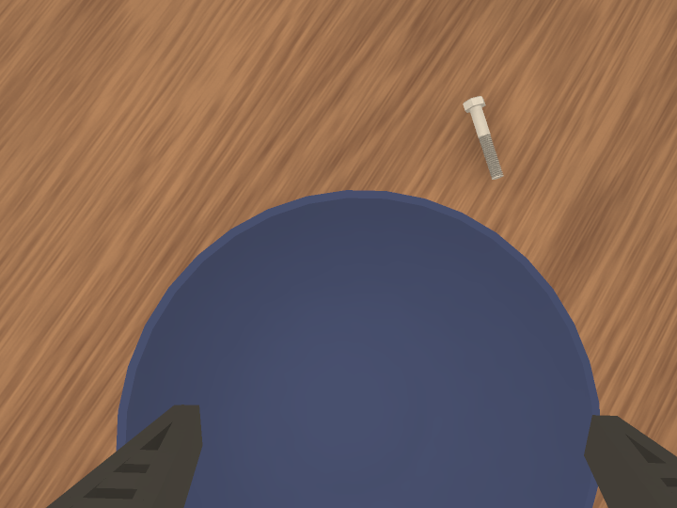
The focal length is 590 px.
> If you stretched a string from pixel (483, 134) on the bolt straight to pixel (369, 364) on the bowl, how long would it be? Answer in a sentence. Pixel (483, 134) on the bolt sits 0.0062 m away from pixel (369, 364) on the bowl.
I think there's been a mix-up: it looks like 0.121 m, not 0.0062 m.
